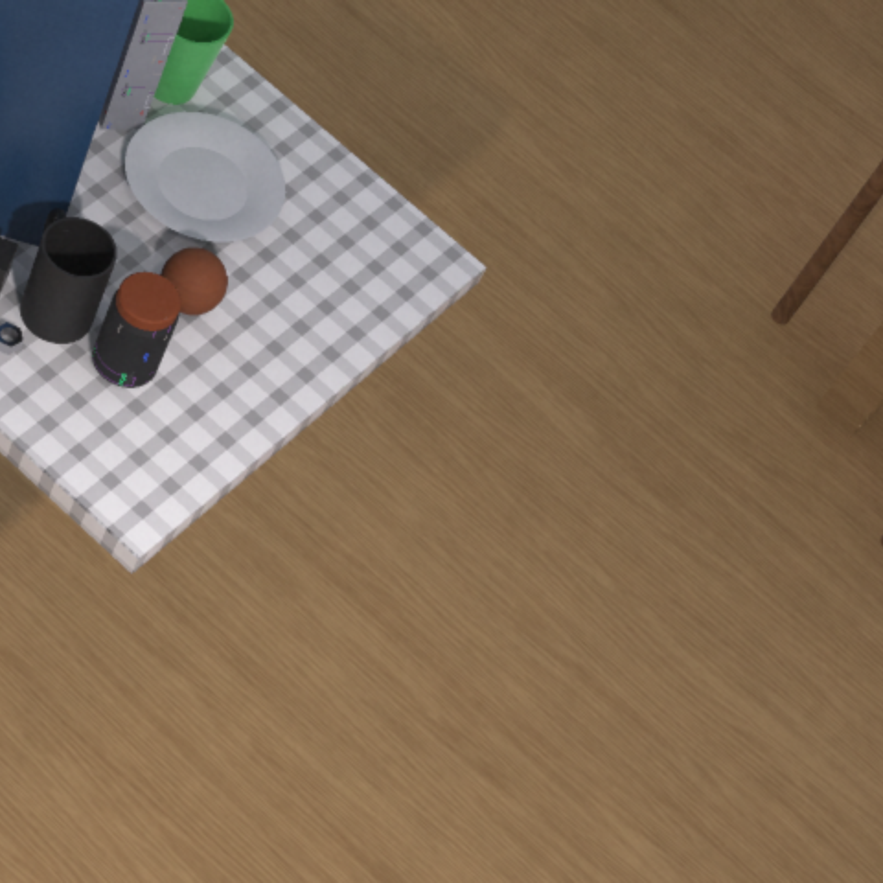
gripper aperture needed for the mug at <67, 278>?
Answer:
0.07 meters
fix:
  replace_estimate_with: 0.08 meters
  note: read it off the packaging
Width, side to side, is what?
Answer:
0.08 meters
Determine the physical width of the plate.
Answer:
0.19 meters
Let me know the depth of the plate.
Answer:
2.98 meters
